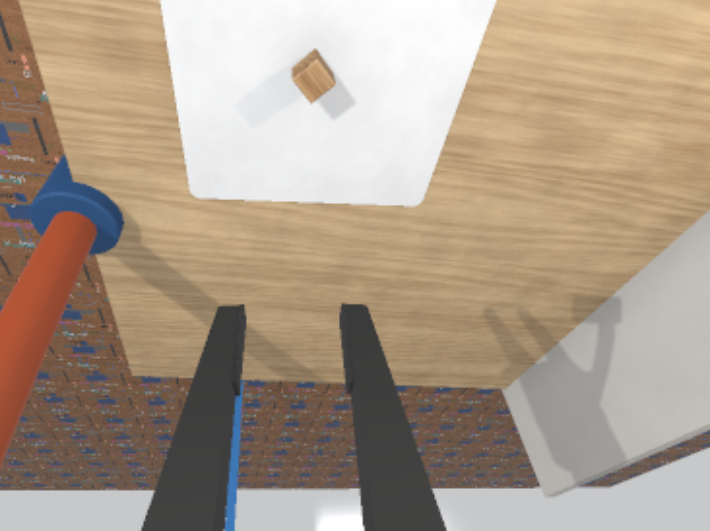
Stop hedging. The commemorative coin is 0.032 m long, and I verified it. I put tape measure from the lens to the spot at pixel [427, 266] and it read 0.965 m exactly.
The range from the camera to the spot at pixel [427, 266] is 0.965 m.
